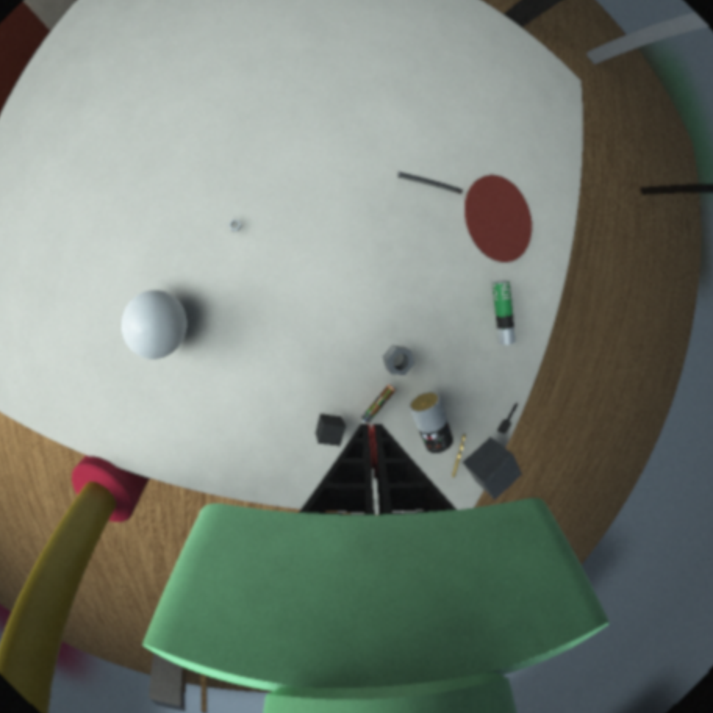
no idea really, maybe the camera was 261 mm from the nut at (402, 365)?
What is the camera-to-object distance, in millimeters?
Approx. 293 mm.
